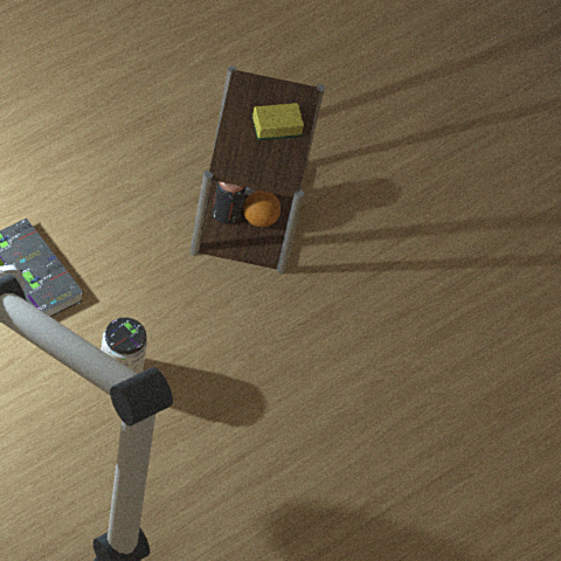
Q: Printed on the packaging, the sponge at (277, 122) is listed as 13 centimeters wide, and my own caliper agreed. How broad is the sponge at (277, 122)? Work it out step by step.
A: Actual size = 13.0 cm, as given
No estimate is needed, so the answer is 13.0 cm.
